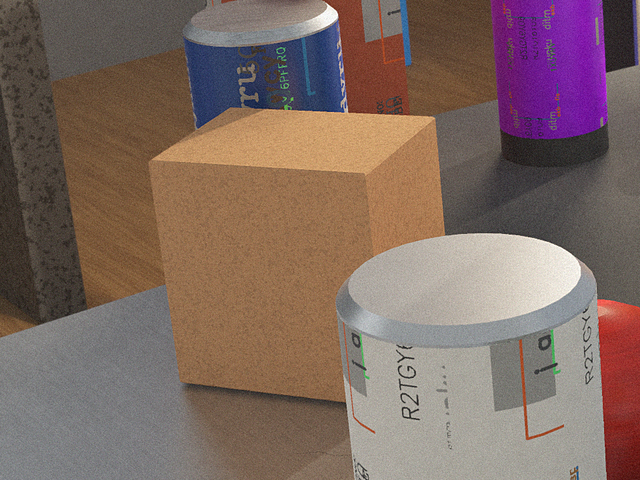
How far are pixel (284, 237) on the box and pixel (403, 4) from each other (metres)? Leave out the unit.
3.439
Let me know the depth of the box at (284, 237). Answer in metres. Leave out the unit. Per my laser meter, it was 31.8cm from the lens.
0.318
